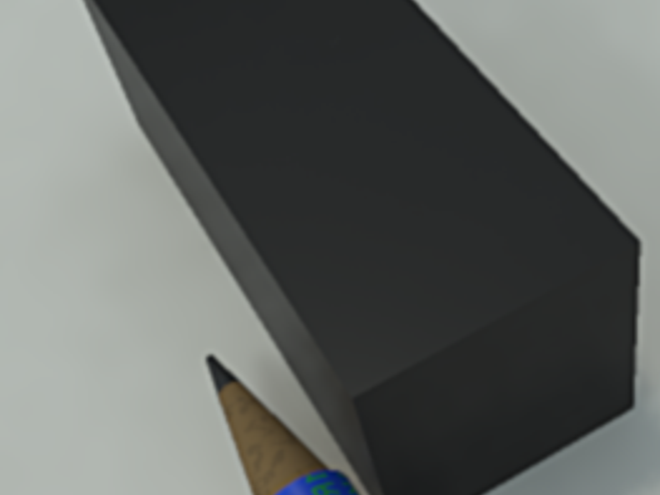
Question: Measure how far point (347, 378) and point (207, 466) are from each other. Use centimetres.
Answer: 6.5 centimeters

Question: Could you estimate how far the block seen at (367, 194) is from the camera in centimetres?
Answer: 20 centimeters

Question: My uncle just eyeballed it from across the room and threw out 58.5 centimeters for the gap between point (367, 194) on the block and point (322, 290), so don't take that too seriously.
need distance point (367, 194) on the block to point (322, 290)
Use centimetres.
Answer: 2.1 centimeters

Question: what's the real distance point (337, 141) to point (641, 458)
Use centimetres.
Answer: 8.1 centimeters

